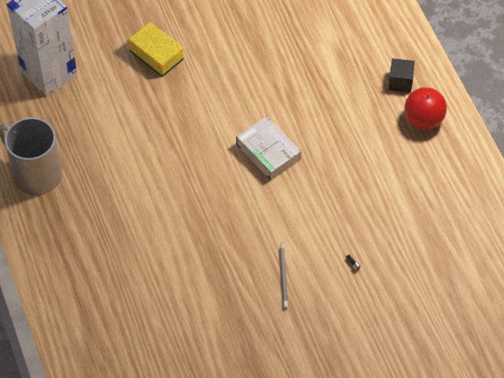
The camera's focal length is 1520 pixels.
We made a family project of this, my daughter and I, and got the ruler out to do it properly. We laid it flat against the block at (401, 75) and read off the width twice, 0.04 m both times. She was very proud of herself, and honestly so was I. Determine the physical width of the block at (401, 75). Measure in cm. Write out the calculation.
Actual size ≈ 4.0 cm (as stated)
There's nothing to calculate: the width is 4.0 cm.
